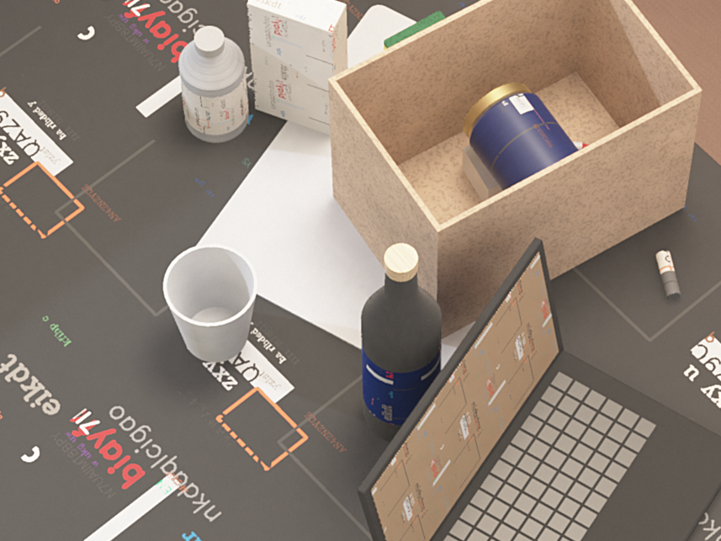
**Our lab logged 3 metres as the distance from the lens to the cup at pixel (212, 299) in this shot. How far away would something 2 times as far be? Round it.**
That comes to 6 metres.

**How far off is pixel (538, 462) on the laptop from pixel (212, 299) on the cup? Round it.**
0.4 metres

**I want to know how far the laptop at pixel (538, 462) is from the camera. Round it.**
The camera is 2.9 metres from the laptop at pixel (538, 462).

